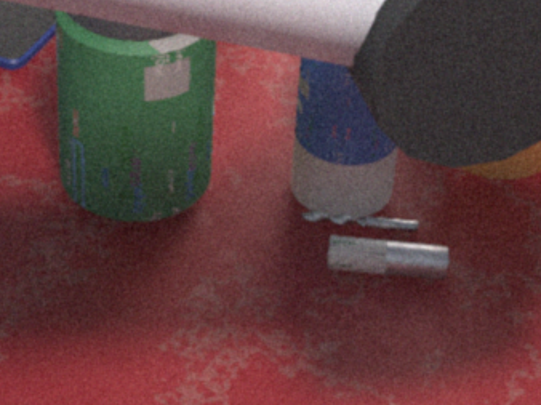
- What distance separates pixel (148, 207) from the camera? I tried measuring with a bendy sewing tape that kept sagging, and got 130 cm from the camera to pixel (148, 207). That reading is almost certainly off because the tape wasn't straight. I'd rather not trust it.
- roughly 97 cm
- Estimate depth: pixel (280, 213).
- roughly 99.6 cm
